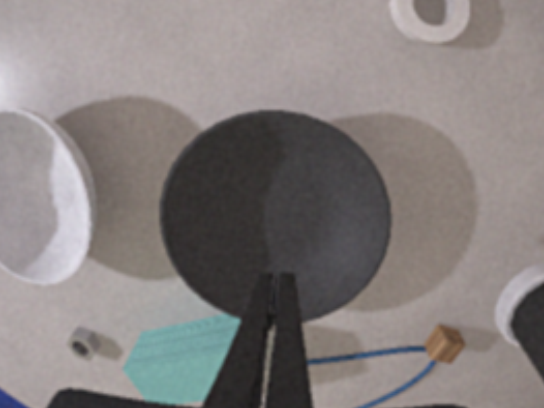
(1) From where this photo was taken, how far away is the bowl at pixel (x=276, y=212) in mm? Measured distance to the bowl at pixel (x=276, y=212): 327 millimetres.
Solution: 327
